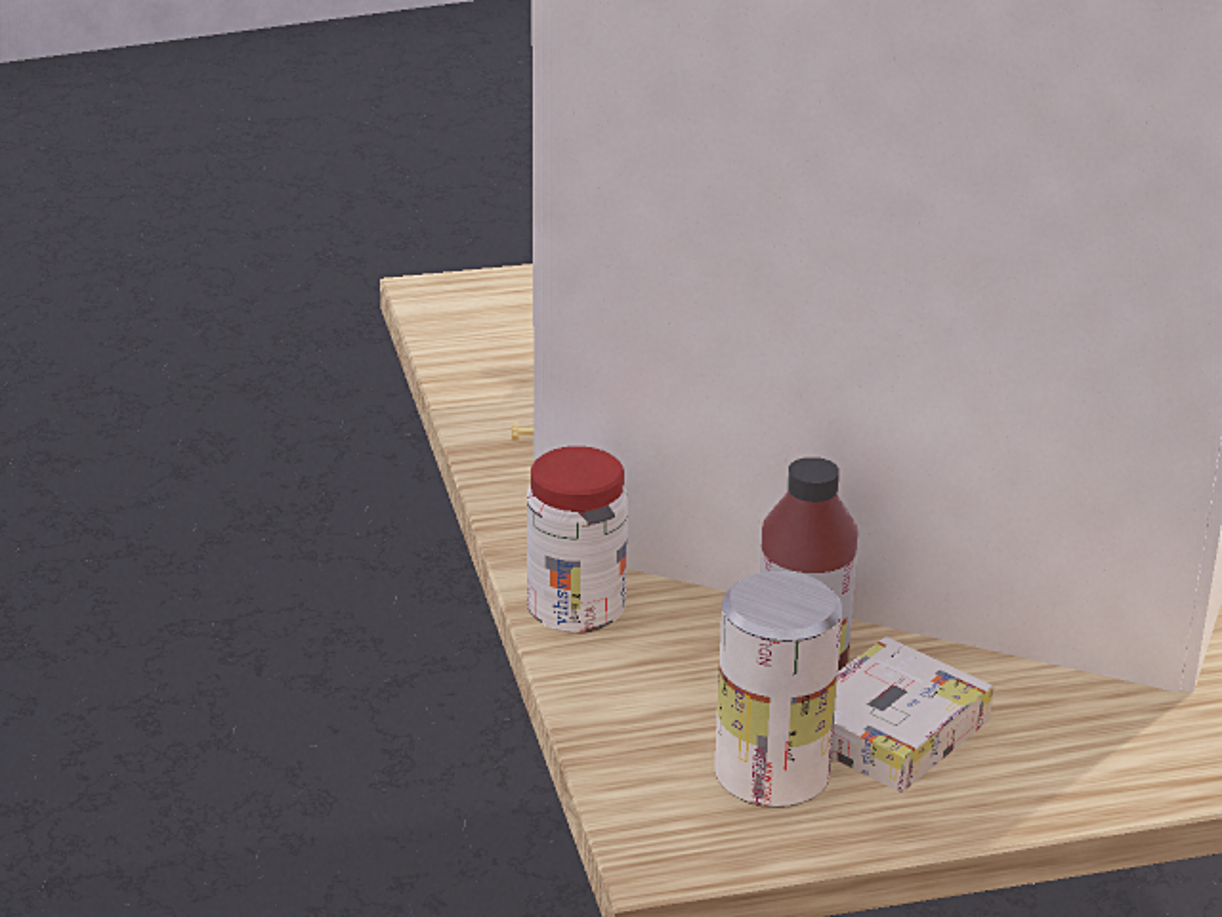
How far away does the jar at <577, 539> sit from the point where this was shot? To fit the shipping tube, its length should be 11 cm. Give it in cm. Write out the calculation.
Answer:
Actual size ≈ 11.6 cm
Edges: (577, 446), (577, 633)
Apparent size = 633 - 446 = 187 px
Focal length ≈ 2420 px
Distance = focal length · actual size / apparent size = 2420 · 11.6 / 187 = 150.1 cm
